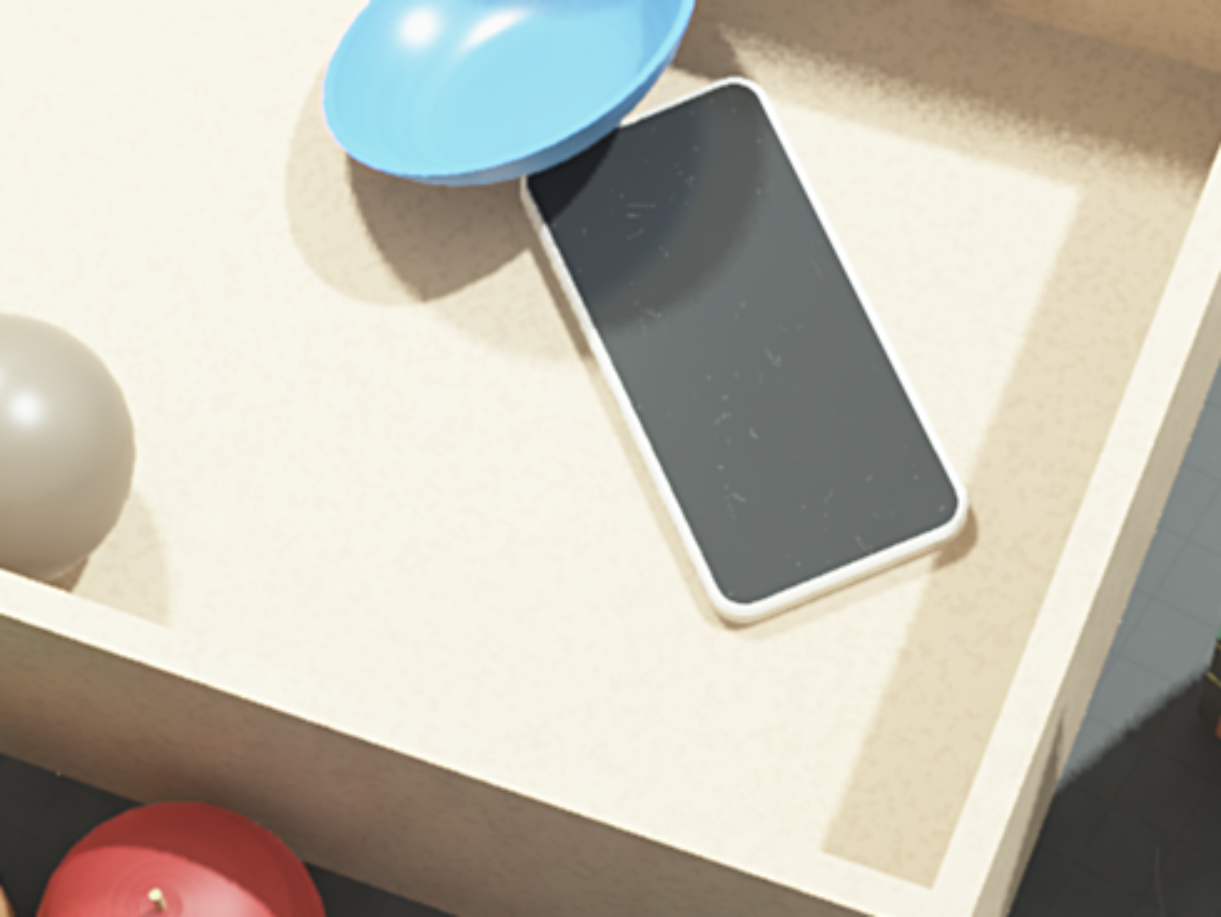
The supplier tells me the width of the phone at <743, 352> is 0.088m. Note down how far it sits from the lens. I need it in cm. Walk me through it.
Real span ≈ 8.8 cm (as stated)
Opposite edges: (621, 408), (865, 294)
Span in the image = √((865 − 621)² + (408 − 294)²) = 269 px
Focal length ≈ 4050 px
Depth = focal length × real span ÷ span in the image = 4050 × 8.8 ÷ 269 = 132.5 cm
